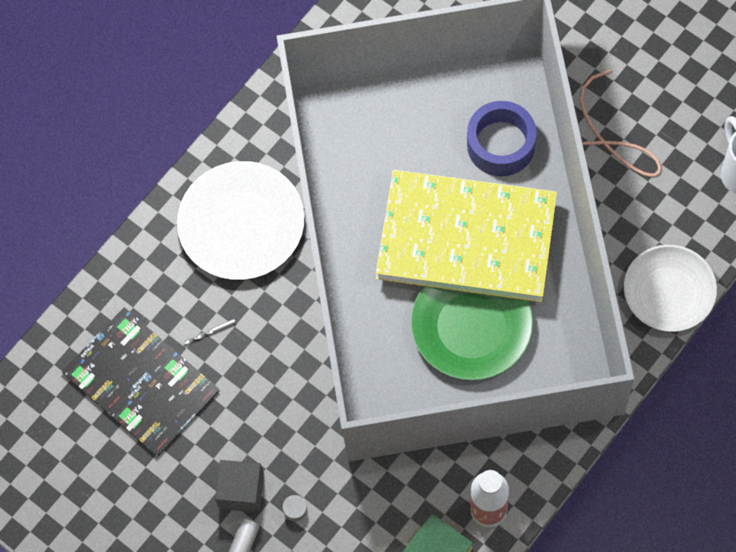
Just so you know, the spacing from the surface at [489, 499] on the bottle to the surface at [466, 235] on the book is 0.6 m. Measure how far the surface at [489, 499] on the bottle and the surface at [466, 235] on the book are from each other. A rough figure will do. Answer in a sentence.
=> The segment joining the surface at [489, 499] on the bottle and the surface at [466, 235] on the book has a length of 0.6 m.
